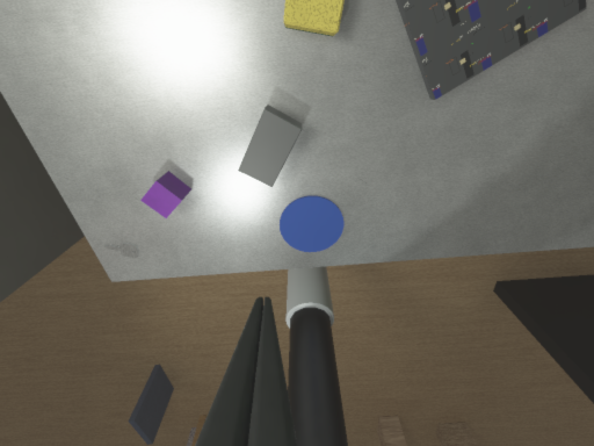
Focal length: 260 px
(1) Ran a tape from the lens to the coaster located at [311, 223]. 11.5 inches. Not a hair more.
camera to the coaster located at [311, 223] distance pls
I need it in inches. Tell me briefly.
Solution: The distance between the lens and the coaster located at [311, 223] is 11.5 inches.
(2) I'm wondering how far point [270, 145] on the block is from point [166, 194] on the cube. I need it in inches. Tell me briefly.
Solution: The distance from point [166, 194] on the cube to point [270, 145] on the block is 4.3 inches.
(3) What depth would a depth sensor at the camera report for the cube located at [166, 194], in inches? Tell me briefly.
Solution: The z-distance from the camera to the cube located at [166, 194] is 9.7 inches.
